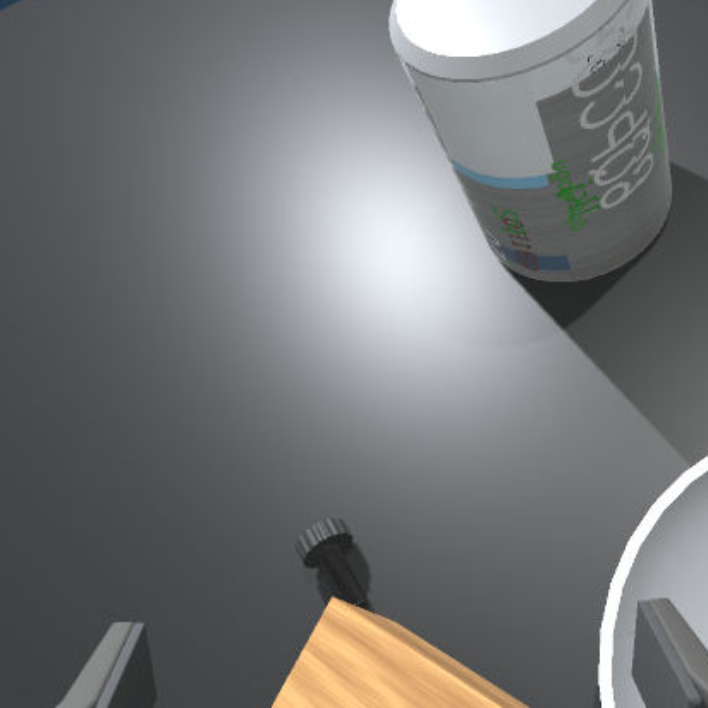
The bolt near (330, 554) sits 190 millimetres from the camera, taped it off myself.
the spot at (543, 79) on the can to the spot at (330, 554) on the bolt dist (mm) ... 125
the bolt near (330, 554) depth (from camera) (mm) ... 190
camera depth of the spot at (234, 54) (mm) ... 337
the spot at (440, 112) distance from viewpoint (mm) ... 162
